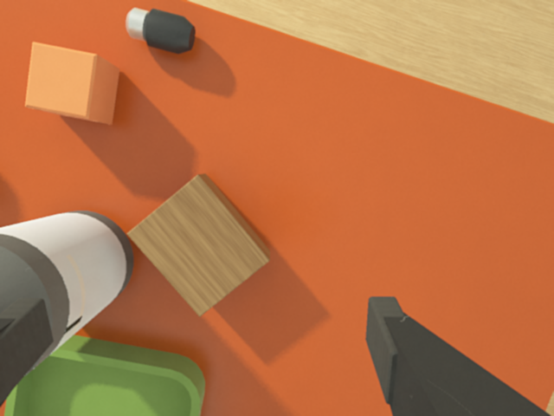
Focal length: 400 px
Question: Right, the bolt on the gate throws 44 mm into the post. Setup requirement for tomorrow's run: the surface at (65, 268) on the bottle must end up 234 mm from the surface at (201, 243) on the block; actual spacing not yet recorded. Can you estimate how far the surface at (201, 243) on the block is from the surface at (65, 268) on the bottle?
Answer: about 78 mm

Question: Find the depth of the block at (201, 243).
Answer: about 247 mm

